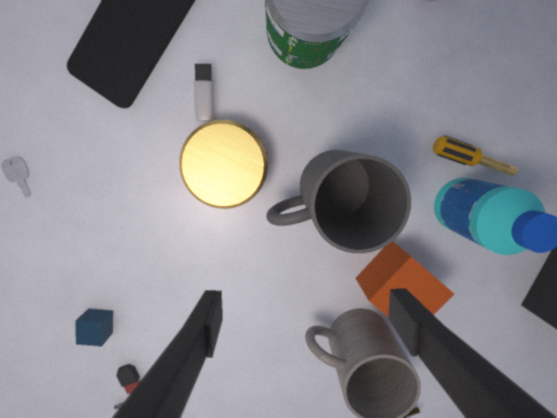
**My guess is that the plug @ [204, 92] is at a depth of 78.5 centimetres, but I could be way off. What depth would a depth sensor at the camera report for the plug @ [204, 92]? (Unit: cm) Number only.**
34.8

